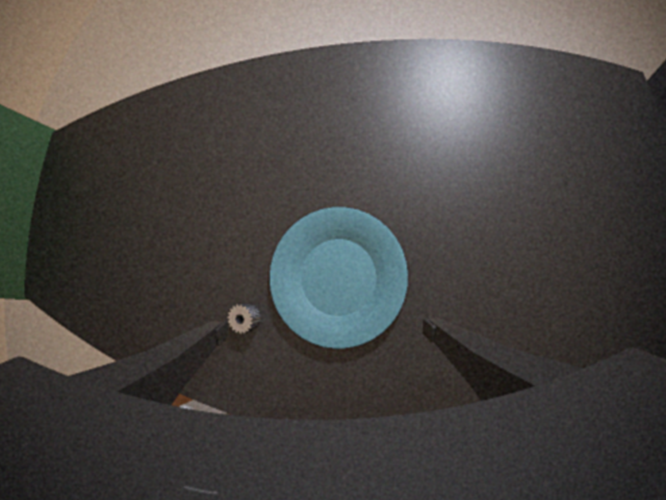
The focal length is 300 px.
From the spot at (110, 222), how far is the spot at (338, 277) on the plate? 41.6 centimetres.
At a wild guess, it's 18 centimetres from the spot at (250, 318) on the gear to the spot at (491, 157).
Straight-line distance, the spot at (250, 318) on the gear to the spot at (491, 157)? 31.3 centimetres.
